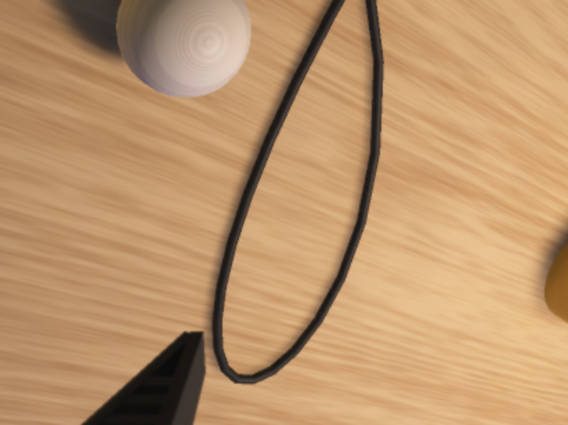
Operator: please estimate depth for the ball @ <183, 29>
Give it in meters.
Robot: 0.284 m
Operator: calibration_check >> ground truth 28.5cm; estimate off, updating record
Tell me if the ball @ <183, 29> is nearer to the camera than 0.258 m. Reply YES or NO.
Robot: NO
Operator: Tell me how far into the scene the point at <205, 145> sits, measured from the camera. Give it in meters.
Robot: 0.37 m
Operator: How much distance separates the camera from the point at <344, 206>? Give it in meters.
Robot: 0.426 m
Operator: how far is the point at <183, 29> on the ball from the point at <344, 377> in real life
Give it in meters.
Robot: 0.275 m
